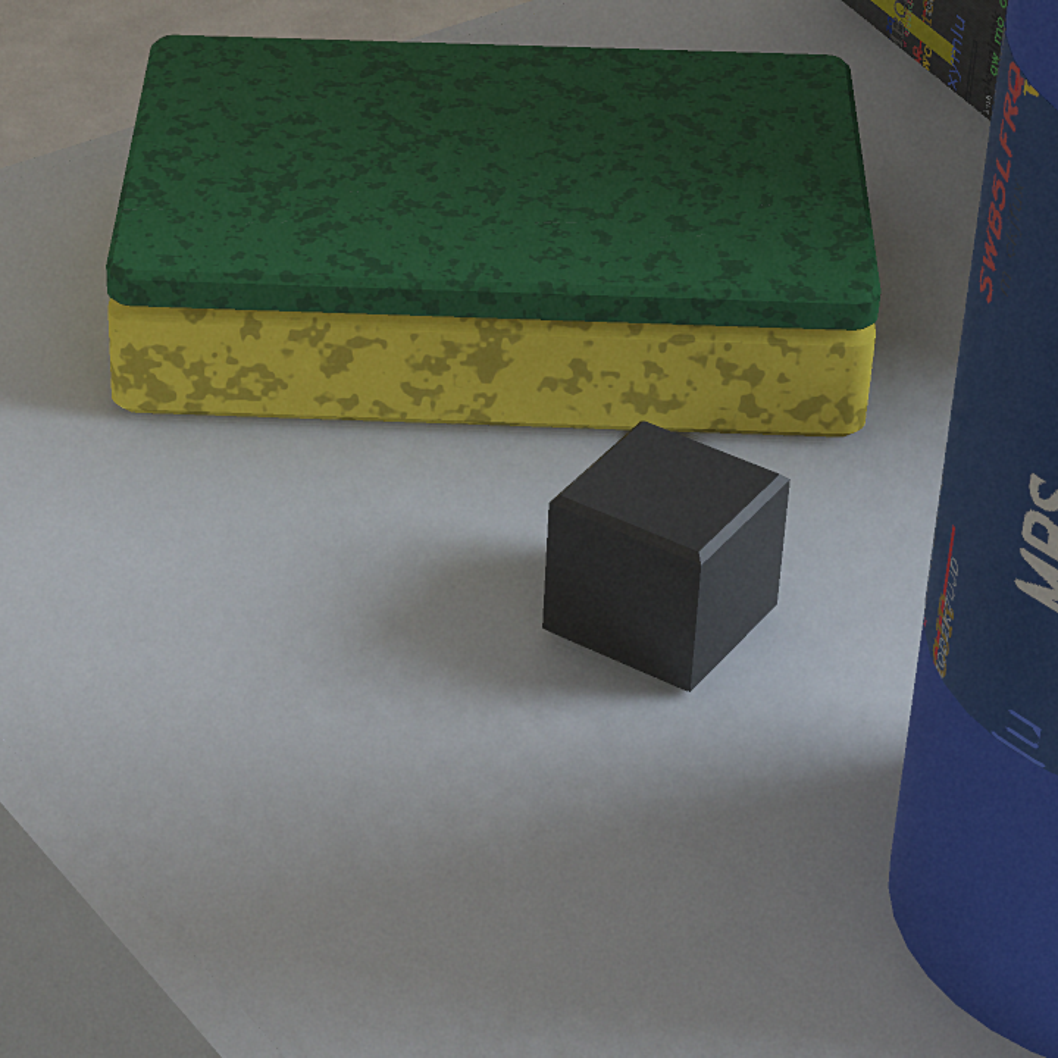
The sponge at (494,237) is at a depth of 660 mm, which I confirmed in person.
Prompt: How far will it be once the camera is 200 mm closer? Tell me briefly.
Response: That comes to 460 mm.

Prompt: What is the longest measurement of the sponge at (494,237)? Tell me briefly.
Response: It's 148 mm long.

